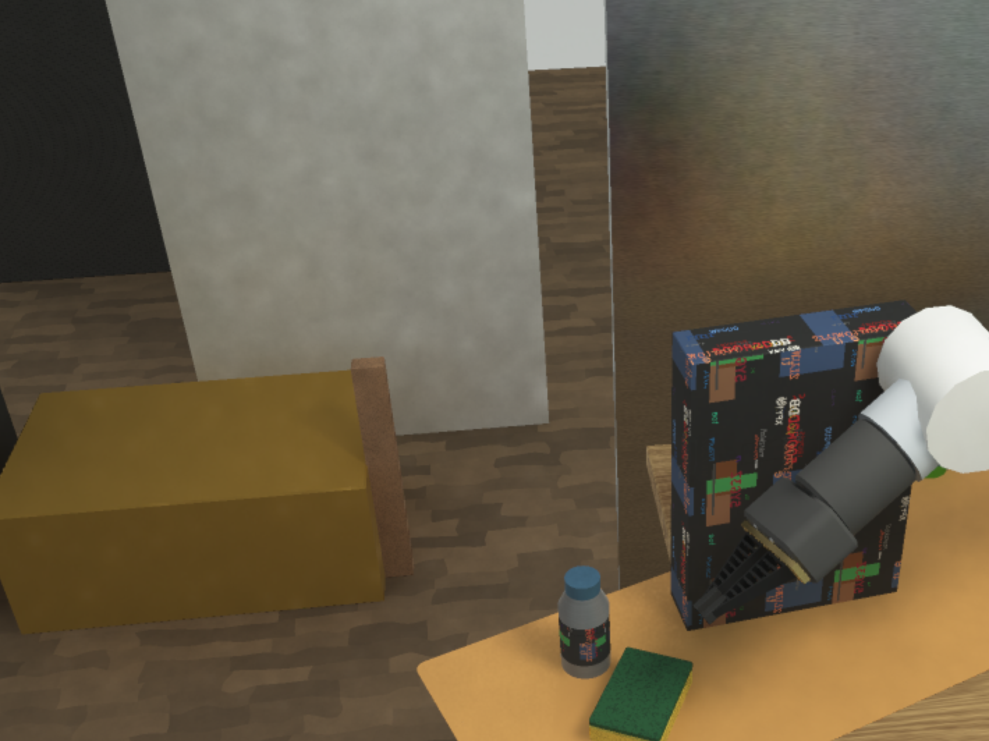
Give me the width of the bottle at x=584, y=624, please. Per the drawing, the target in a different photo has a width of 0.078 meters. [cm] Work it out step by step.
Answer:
Distance ~ 106.9 cm
Edges: (559, 622), (609, 621)
Apparent size = sqrt((609 - 559)**2 + (622 - 621)**2) = 50 px
Focal length ~ 1270 px
Real size = distance * apparent size / focal length = 106.9 * 50 / 1270 = 4.2 cm
